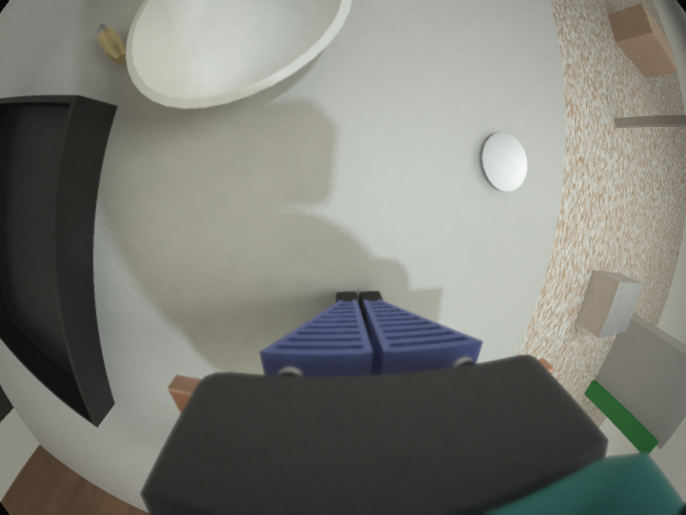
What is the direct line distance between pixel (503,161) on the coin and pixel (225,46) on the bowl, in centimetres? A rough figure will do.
about 12 cm
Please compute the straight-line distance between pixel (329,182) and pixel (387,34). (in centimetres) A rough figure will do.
about 6 cm
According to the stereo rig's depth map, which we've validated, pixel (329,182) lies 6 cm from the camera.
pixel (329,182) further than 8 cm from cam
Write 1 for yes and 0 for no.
0
